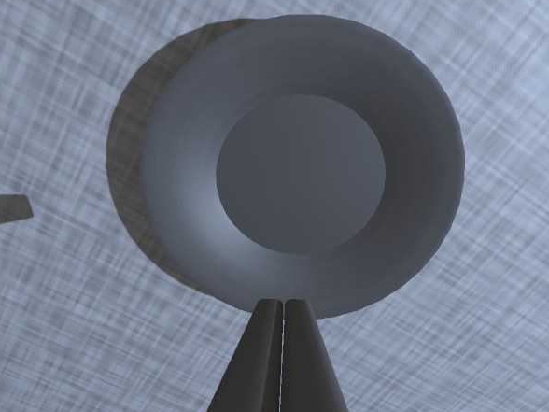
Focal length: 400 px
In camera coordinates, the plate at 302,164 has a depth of 20.3cm.
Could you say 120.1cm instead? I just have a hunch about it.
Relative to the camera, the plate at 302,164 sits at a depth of 20.3cm.
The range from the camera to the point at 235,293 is 22cm.
